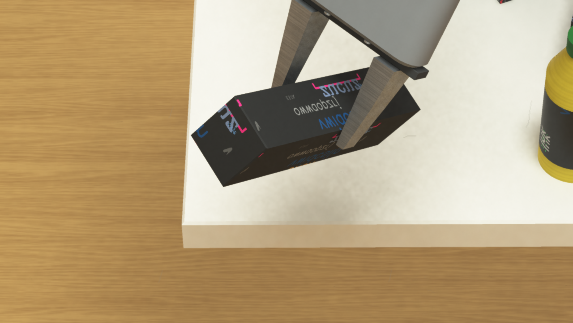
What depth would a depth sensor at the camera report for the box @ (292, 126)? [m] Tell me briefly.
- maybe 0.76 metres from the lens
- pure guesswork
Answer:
About 1.32 metres from the camera.
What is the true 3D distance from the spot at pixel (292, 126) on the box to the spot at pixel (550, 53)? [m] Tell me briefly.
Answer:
Close to 0.43 metres.
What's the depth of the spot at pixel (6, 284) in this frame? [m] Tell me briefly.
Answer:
I'd estimate 2.72 metres.
